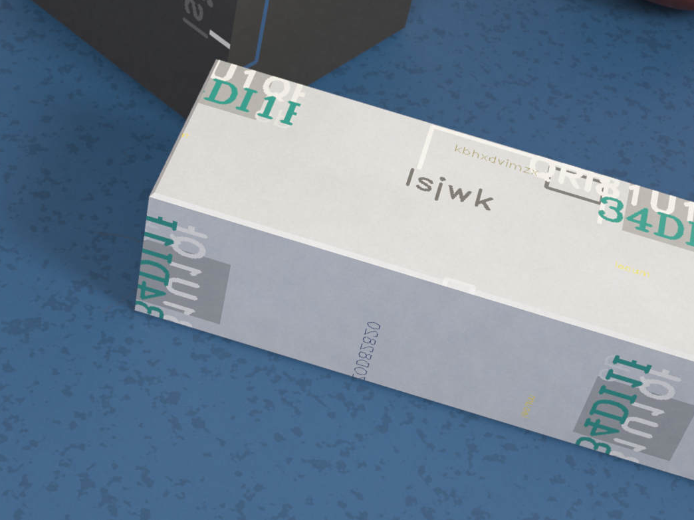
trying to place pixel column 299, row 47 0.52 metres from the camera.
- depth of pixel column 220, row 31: 0.385 metres.
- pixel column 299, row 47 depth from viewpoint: 0.412 metres.
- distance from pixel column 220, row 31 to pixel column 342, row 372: 0.085 metres.
